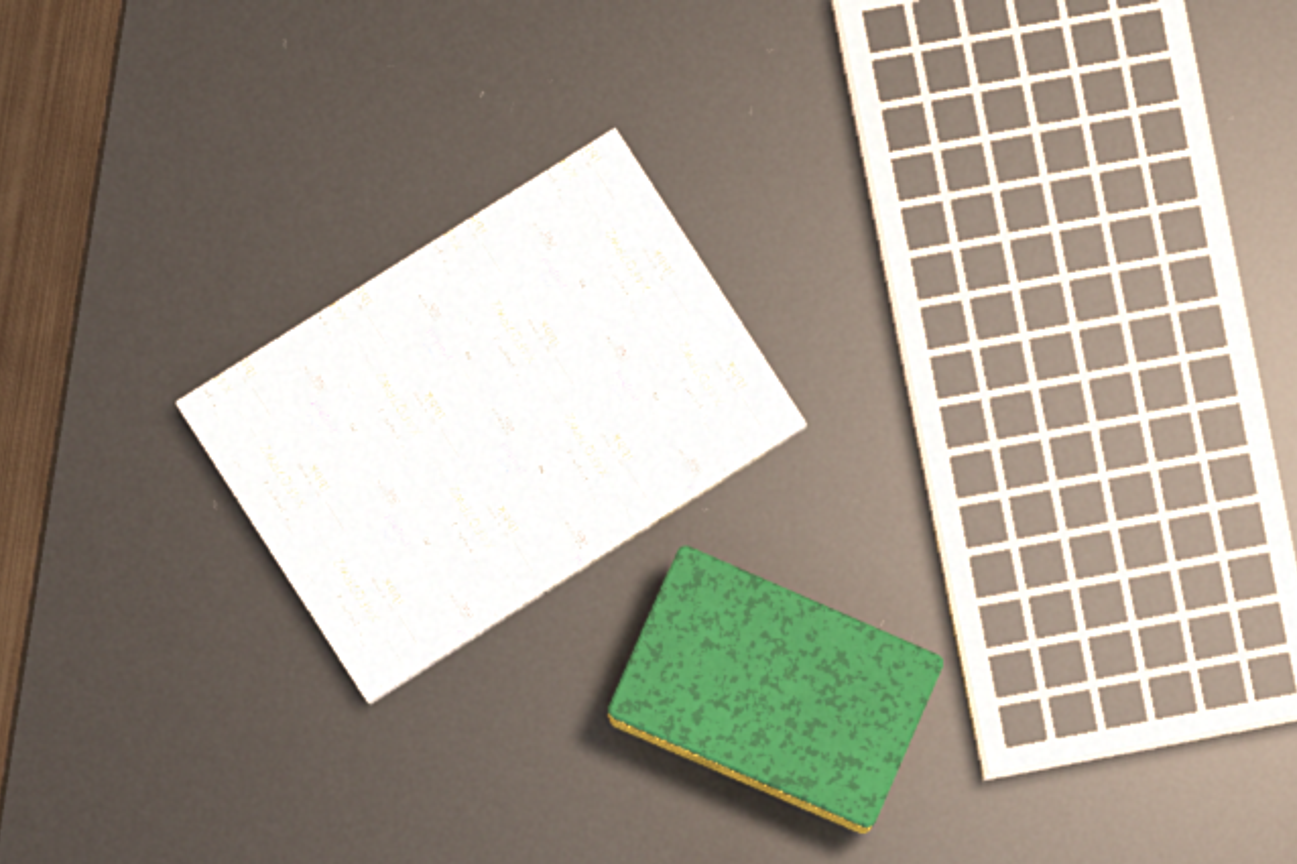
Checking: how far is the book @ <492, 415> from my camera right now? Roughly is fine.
1.7 metres.
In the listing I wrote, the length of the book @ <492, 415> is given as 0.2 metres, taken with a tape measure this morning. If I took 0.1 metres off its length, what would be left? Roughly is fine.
0.1 metres.
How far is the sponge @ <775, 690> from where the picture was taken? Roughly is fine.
1.8 metres.
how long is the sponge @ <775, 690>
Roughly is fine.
0.1 metres.
